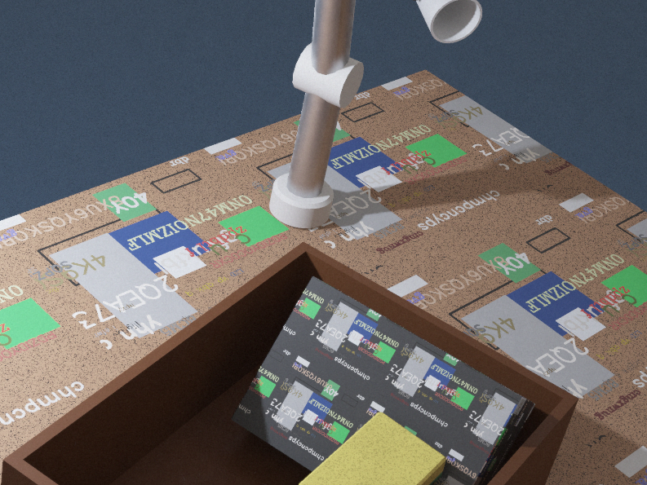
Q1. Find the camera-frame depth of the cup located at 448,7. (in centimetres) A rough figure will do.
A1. That's 175 centimeters.

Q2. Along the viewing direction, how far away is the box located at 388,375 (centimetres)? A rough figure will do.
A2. Depth: 122 centimeters.

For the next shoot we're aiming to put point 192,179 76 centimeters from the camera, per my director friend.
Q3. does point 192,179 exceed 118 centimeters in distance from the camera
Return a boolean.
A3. True

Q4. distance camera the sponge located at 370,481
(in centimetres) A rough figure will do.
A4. Looks like 115 centimeters.

